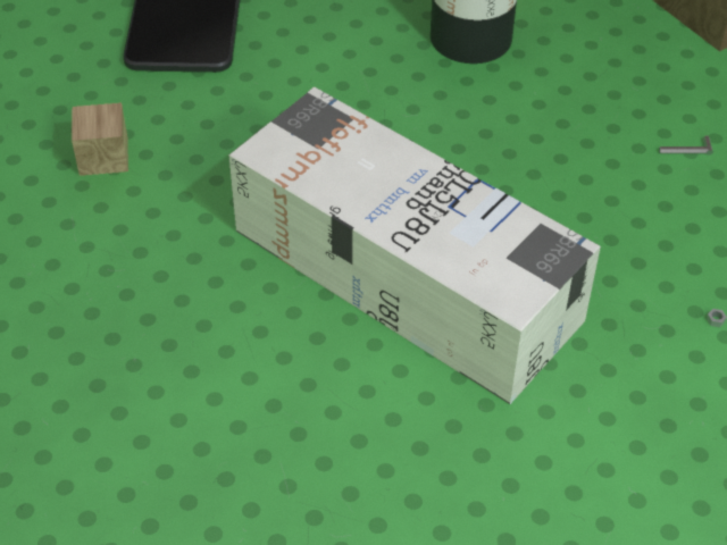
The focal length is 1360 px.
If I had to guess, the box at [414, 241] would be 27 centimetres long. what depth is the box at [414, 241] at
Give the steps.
Real span ≈ 22.4 cm
Edge pixels: (254, 135), (571, 335)
Apparent span = sqrt((571 - 254)^2 + (335 - 135)^2) = 375 px
Depth = focal length * real span / apparent span = 1360 * 22.4 / 375 = 81.2 cm
